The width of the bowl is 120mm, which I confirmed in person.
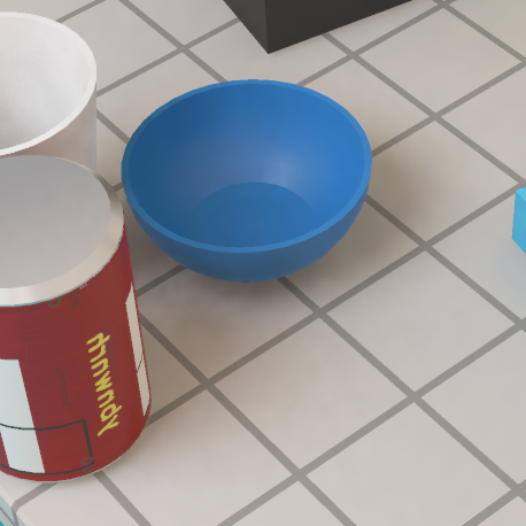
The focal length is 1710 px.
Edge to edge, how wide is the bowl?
120mm
